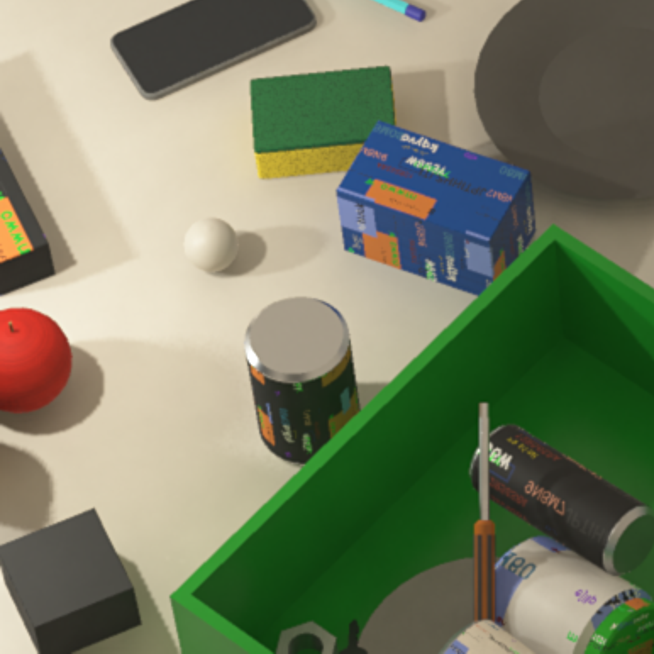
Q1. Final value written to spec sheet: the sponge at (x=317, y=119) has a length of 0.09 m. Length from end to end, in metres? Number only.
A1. 0.09

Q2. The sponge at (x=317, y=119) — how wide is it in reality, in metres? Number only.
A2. 0.06

